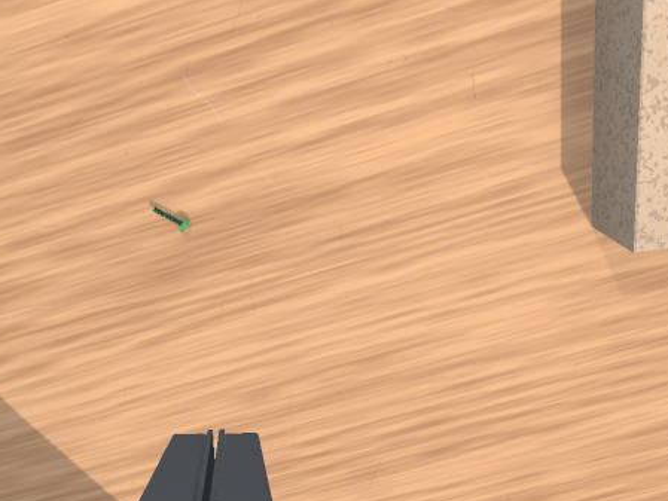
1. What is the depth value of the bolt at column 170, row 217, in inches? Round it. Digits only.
14
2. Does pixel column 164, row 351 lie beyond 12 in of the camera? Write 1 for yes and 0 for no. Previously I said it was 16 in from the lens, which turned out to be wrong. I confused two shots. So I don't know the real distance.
1.
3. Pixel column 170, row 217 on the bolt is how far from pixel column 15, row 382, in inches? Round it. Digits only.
5
